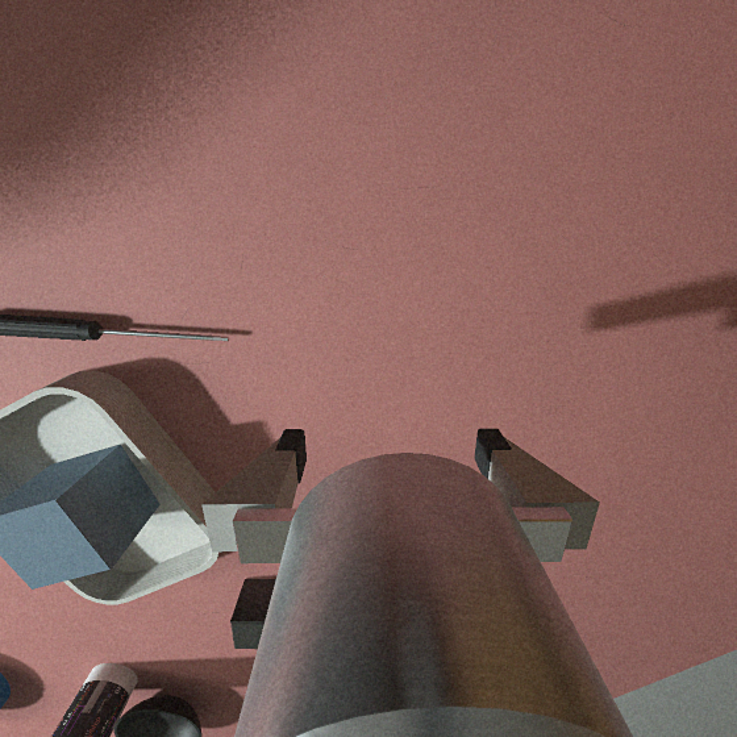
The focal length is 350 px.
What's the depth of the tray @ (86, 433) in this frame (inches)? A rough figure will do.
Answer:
Measured from the camera, the tray @ (86, 433) is 10 inches away.
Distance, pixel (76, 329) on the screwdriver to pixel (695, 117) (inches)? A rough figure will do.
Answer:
The straight-line distance between pixel (76, 329) on the screwdriver and pixel (695, 117) is 15 inches.
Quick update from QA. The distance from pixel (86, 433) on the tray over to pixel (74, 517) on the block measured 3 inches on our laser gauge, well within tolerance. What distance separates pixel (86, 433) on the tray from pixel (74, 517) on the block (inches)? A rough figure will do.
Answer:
Between pixel (86, 433) on the tray and pixel (74, 517) on the block, the distance is 3 inches.
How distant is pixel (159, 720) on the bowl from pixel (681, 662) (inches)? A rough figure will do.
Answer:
The direct distance between pixel (159, 720) on the bowl and pixel (681, 662) works out to 25 inches.
